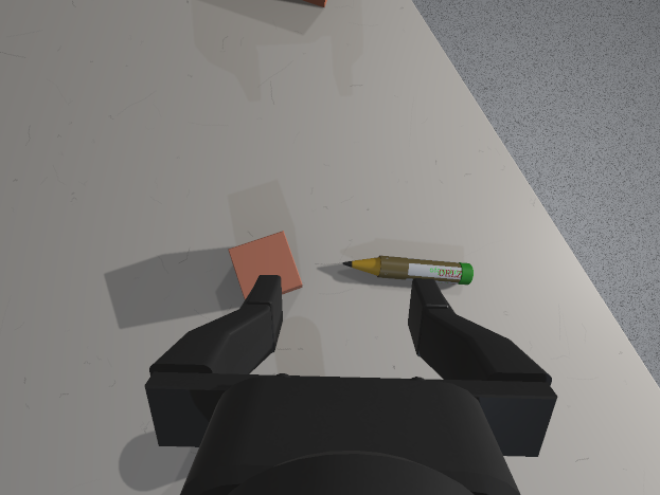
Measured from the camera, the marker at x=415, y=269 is 0.282 meters away.
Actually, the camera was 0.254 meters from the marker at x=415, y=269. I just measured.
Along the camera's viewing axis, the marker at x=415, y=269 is 0.254 meters out.
